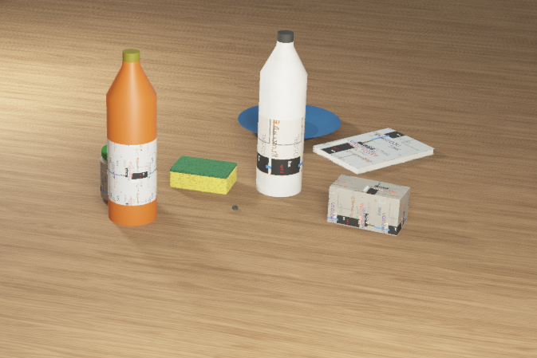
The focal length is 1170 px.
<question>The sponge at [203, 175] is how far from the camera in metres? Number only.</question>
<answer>2.23</answer>
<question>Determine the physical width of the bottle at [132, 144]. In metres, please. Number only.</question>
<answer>0.09</answer>
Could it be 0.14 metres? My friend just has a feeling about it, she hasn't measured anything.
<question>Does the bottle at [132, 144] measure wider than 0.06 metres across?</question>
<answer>yes</answer>
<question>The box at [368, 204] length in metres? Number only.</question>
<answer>0.14</answer>
